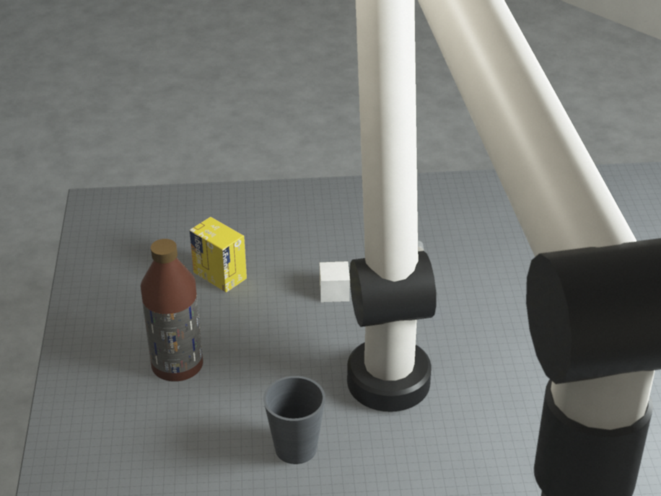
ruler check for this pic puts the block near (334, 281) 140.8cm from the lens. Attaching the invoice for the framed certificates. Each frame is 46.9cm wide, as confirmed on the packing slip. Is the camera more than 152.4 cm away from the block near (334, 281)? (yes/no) No.
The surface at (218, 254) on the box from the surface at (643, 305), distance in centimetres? 85.5 cm.
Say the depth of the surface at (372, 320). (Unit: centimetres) 121 cm.
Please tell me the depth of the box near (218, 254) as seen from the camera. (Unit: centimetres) 141.1 cm.
